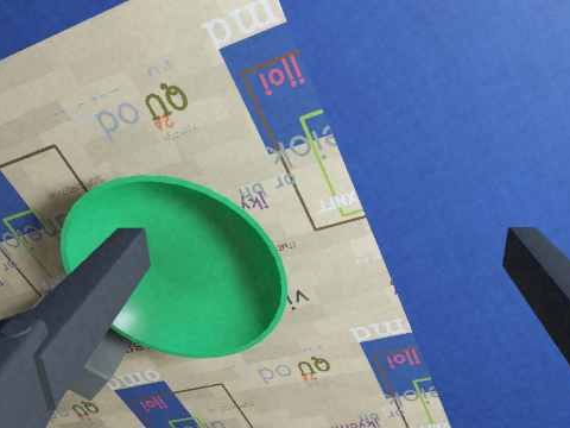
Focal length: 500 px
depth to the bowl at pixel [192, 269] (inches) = 10.7
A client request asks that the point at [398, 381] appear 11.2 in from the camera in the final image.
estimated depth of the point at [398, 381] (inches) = 11.7
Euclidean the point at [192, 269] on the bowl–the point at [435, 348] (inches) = 5.6
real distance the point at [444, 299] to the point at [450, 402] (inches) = 3.3
